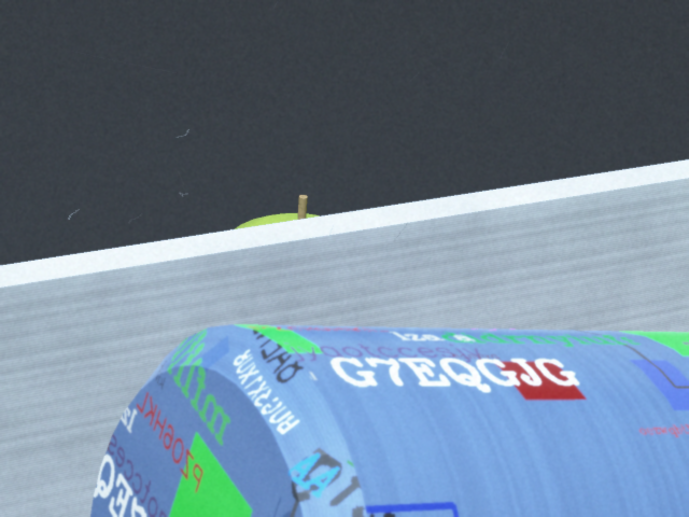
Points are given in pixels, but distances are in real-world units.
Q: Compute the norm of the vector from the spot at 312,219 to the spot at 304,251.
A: Roughly 1.1cm.
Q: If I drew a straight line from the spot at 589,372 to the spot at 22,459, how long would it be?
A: Roughly 16cm.
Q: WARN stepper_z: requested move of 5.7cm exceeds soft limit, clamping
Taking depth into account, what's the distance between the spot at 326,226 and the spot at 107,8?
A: Roughly 49cm.
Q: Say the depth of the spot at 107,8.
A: Roughly 88.8cm.
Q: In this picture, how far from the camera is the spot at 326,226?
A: Roughly 42.3cm.
